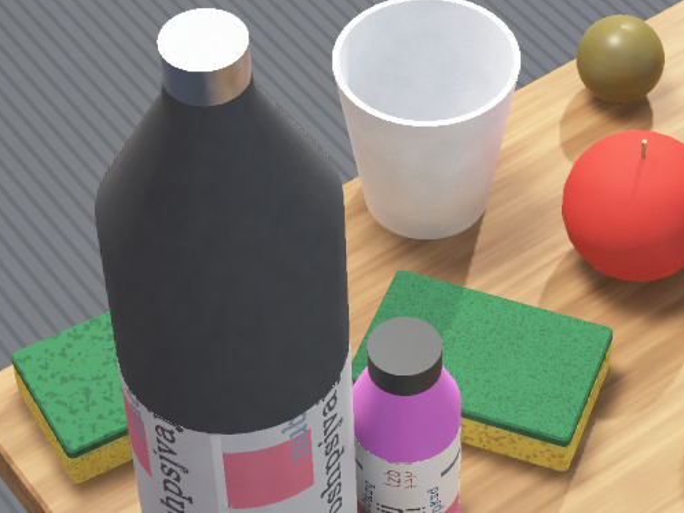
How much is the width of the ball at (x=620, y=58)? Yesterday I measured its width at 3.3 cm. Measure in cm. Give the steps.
Actual size ~ 3.3 cm (your figure)
So the width is 3.3 cm.
